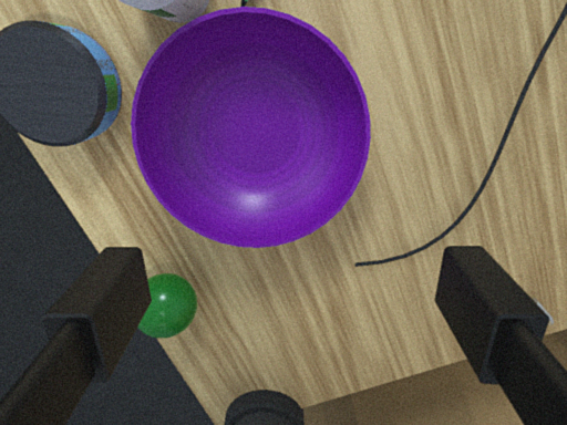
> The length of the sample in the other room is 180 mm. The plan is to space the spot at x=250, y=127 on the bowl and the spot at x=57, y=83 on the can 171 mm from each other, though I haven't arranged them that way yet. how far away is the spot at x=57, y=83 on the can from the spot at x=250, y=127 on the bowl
About 139 mm.
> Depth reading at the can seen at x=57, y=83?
About 260 mm.
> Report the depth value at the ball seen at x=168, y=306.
About 311 mm.
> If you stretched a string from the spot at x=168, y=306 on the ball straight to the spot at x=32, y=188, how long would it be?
About 1076 mm.
